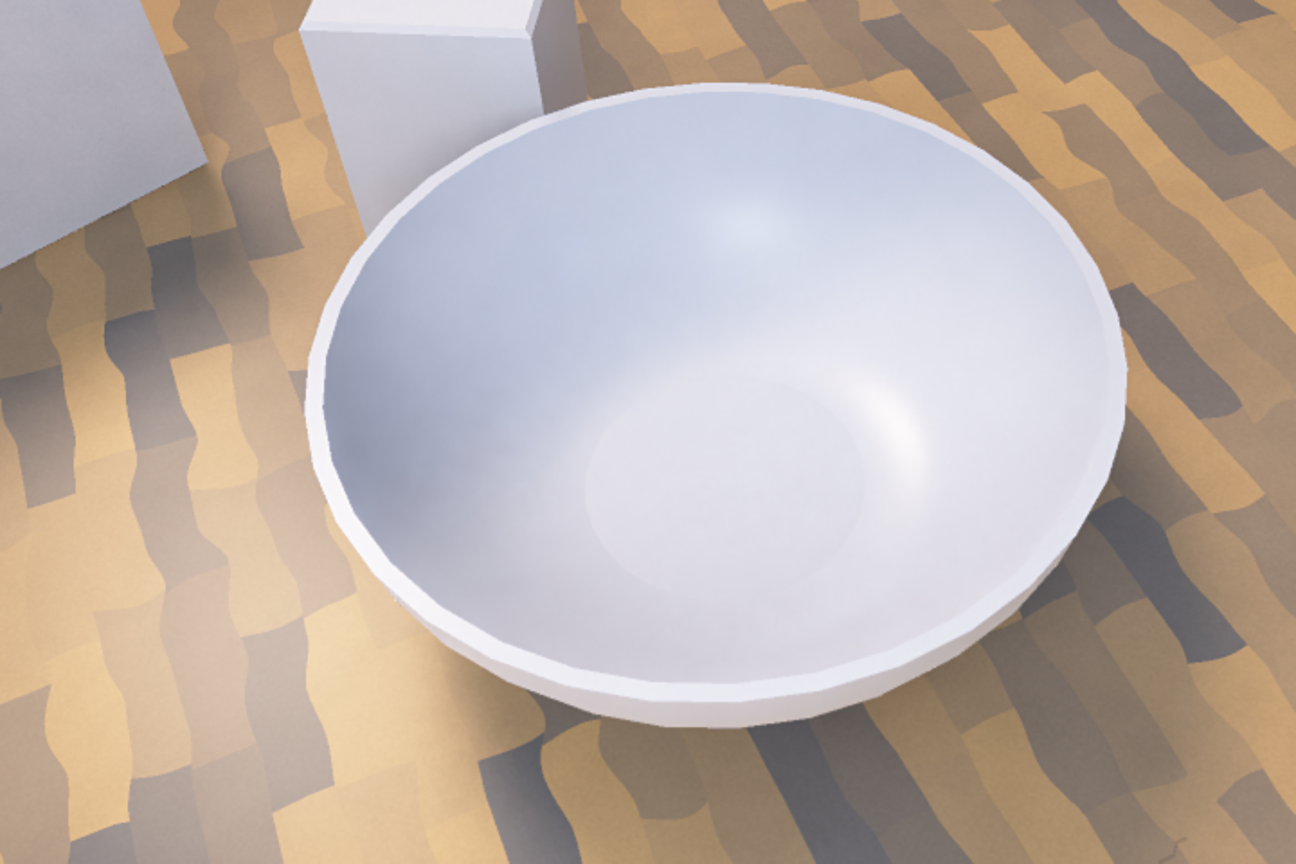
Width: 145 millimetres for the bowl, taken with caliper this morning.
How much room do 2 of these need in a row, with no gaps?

290 millimetres

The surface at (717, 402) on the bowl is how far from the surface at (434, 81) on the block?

93 millimetres

